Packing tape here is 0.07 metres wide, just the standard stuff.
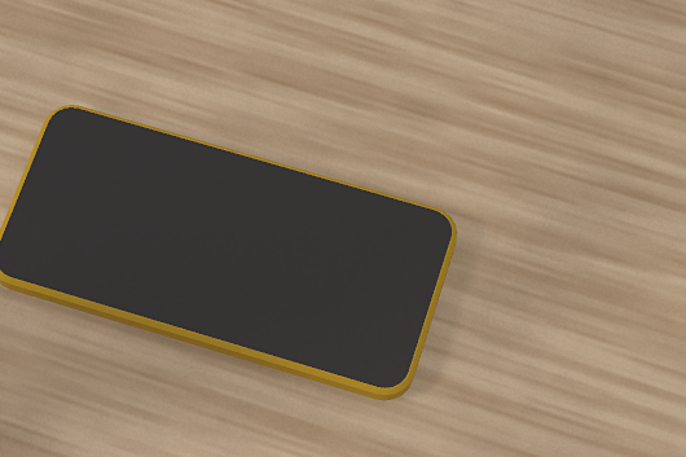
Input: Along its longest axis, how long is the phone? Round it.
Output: It's 0.15 metres long.
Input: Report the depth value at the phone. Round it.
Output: Looks like 0.88 metres.
